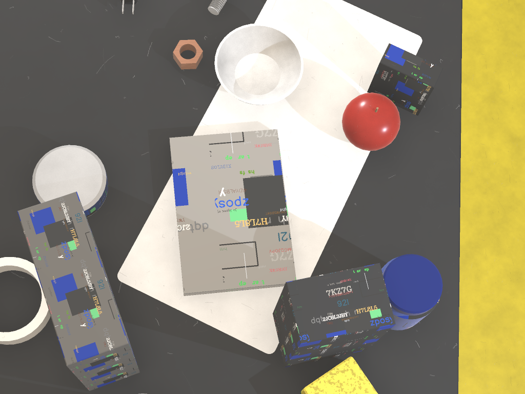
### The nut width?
~36 mm.

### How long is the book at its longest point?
~193 mm.

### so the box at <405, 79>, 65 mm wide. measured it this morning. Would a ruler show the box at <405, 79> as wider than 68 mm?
No.

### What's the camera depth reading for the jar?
~962 mm.

